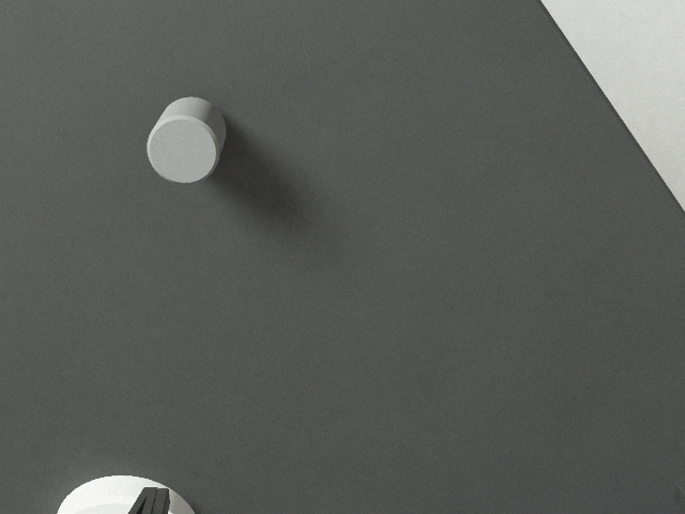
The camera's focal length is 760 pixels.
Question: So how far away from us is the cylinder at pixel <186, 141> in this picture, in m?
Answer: 0.328 meters

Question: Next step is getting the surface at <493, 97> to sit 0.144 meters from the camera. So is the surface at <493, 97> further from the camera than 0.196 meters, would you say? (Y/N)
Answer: Y

